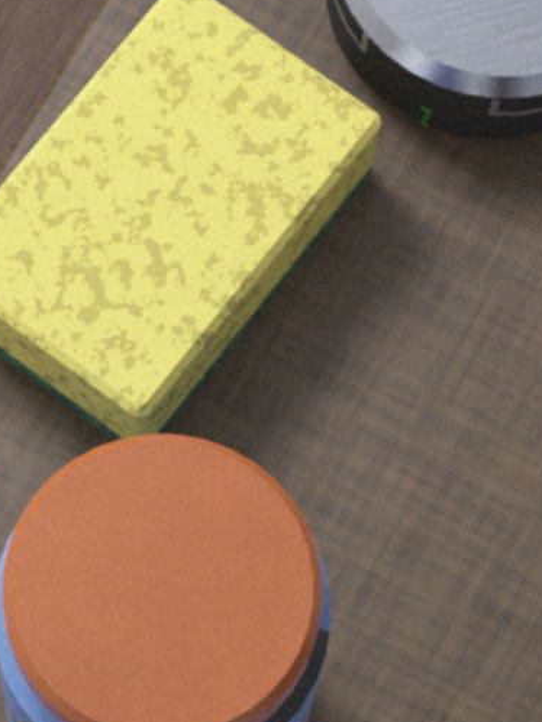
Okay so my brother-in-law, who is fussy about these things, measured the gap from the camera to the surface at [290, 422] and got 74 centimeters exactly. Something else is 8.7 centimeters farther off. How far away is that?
82.7 centimeters
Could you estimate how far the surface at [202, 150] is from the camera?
72.5 centimeters
